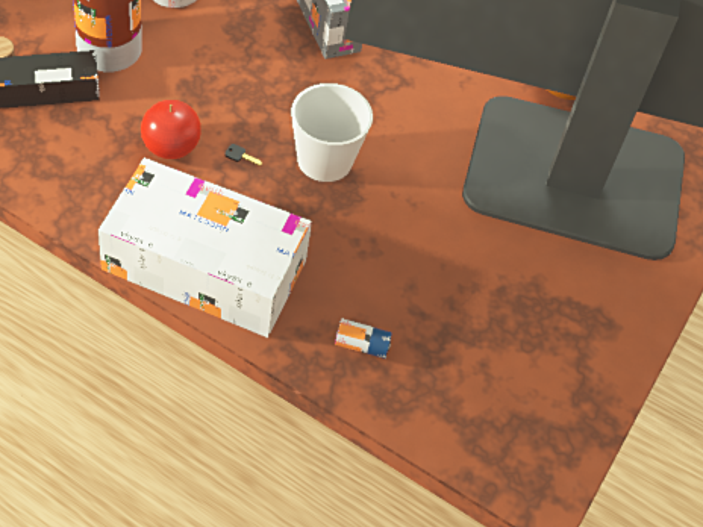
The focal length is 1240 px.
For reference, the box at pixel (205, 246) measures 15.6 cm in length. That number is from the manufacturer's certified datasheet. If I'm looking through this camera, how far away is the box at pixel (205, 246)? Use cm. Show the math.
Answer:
Physical span = 15.6 cm (your figure)
Edge pixels: (114, 208), (294, 281)
Apparent span = √((294 - 114)² + (281 - 208)²) = 194 px
Depth = focal length · physical span / apparent span = 1240 · 15.6 / 194 = 99.7 cm
